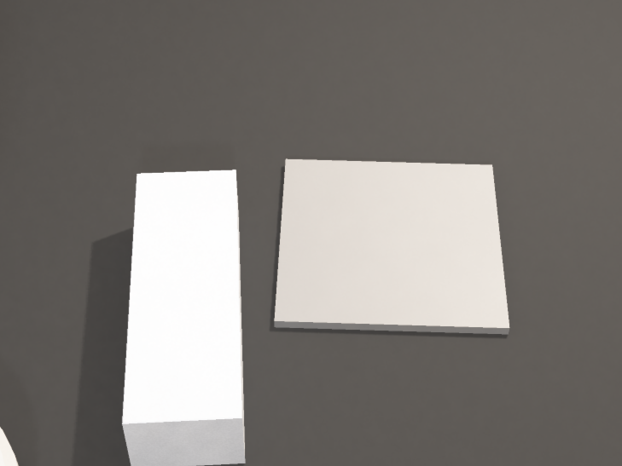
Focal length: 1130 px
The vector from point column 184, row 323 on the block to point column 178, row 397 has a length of 1.4 in.
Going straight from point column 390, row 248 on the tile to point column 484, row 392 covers 3.4 in.
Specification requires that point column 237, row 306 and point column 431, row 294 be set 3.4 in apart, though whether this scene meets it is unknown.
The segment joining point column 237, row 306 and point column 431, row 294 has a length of 3.7 in.
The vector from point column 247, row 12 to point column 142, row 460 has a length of 12 in.
